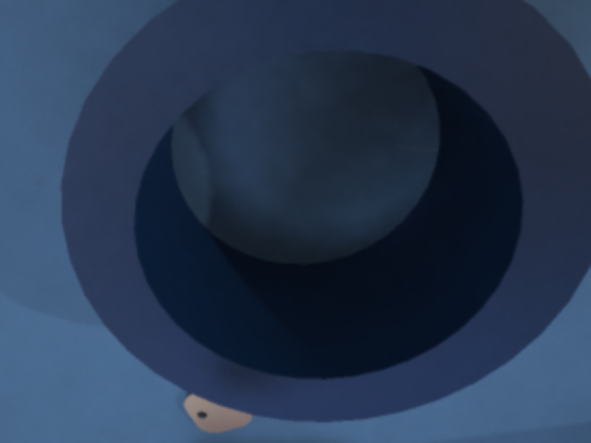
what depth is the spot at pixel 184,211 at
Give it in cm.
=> 14.2 cm
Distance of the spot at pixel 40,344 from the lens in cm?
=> 17.2 cm
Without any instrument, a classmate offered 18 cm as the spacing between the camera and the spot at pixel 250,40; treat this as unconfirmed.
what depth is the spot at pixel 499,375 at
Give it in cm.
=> 19 cm
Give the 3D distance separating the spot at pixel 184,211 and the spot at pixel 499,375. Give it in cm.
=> 12.8 cm
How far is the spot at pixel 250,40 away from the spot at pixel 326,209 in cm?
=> 7.8 cm
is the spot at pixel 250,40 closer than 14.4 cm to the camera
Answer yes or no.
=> yes
